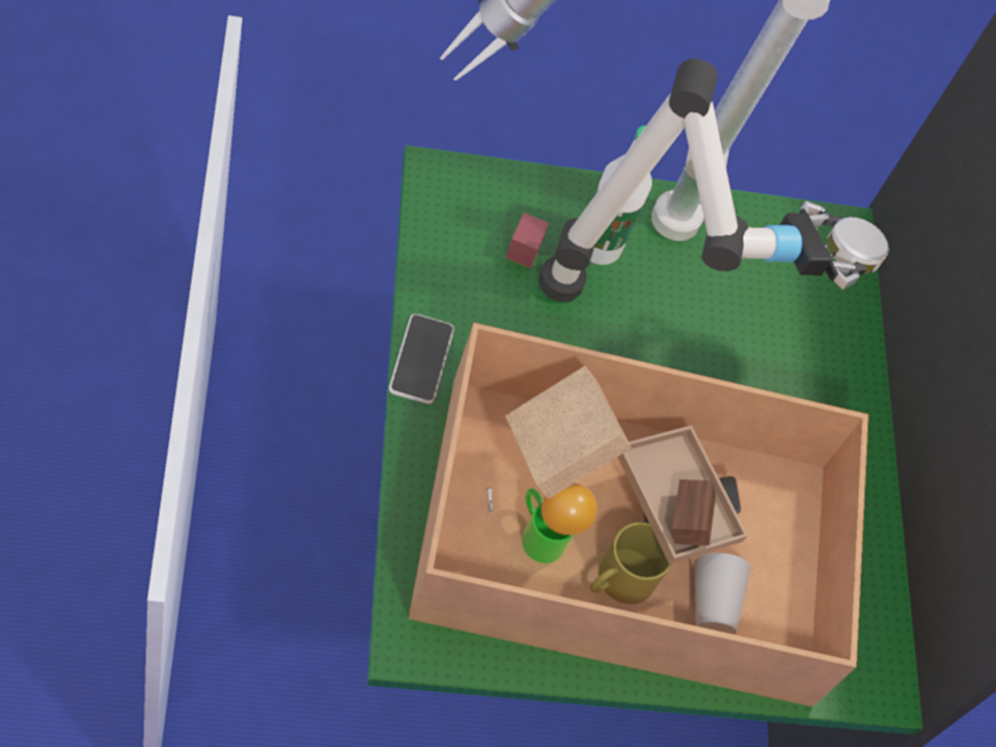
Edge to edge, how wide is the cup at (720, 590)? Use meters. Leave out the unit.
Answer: 0.07
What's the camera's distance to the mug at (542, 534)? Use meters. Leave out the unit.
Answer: 2.44
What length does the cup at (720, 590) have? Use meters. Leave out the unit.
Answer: 0.11
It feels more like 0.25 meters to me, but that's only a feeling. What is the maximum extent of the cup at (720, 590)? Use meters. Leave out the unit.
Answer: 0.11
